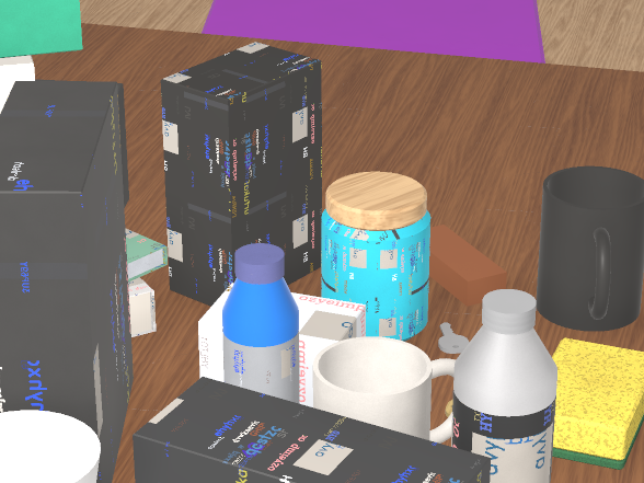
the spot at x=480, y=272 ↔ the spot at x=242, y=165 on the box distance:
19.4 cm
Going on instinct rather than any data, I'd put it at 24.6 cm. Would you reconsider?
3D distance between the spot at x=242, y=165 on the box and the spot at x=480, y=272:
19.4 cm
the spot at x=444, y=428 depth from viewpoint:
109.7 cm
